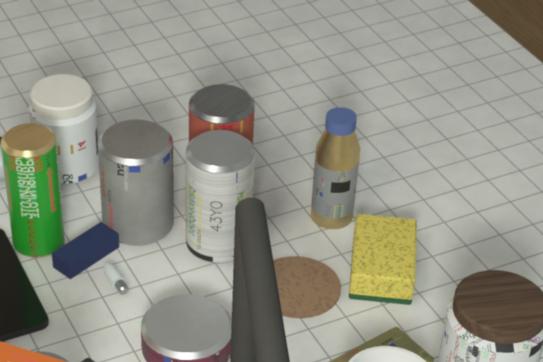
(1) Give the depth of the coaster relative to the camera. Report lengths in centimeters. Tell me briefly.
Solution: 126.4cm from the camera.
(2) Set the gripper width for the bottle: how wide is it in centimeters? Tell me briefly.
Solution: It measures about 4.4cm.
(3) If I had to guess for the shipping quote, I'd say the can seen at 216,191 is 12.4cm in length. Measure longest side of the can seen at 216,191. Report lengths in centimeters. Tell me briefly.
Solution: It comes to about 13.3cm.
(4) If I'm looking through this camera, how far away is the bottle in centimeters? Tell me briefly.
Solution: The bottle sits about 128.2cm away.
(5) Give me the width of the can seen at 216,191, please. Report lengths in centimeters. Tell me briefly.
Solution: I'd estimate 6.4cm.
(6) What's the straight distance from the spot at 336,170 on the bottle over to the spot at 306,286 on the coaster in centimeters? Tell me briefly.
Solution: About 12.1cm.
